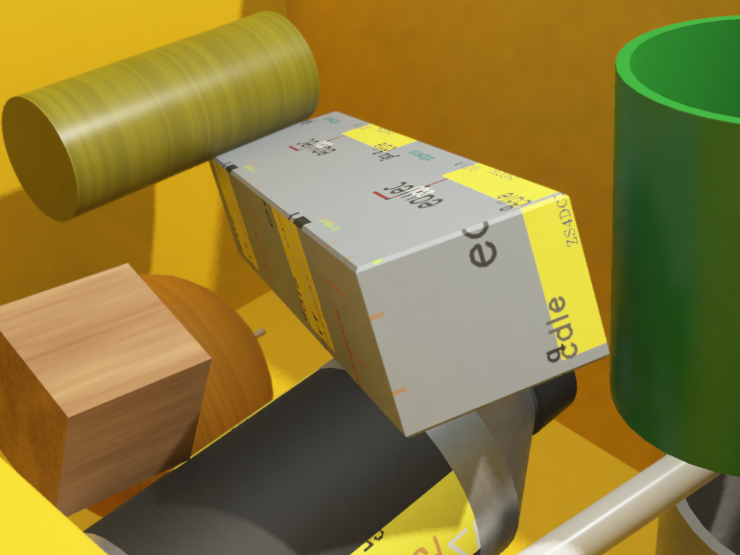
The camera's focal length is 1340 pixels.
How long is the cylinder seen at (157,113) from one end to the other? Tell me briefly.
My estimate is 97 millimetres.
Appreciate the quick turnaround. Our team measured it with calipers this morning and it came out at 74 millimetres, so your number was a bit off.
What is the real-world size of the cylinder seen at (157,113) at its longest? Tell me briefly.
It's 74 millimetres long.
